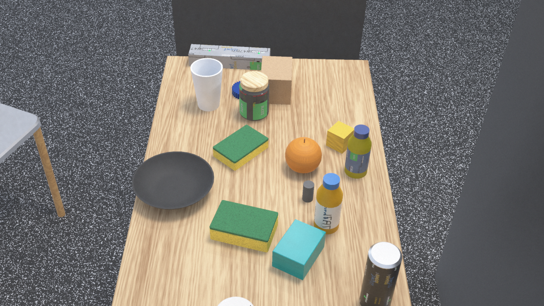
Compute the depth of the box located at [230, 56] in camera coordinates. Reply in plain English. The camera is 157.3 cm from the box located at [230, 56].
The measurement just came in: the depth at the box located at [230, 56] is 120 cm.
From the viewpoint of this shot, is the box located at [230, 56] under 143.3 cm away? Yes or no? Yes.
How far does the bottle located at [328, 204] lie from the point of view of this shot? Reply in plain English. That's 88.3 cm.
